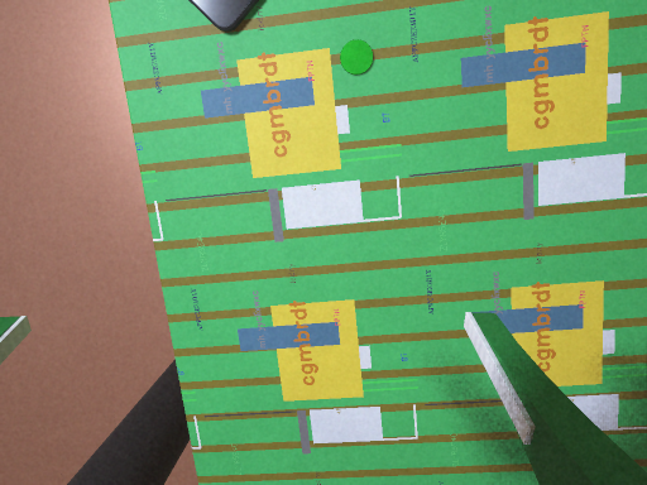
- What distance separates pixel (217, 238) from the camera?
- 358 mm.
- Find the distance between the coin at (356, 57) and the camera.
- 320 mm.
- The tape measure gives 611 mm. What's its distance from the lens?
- 611 mm.
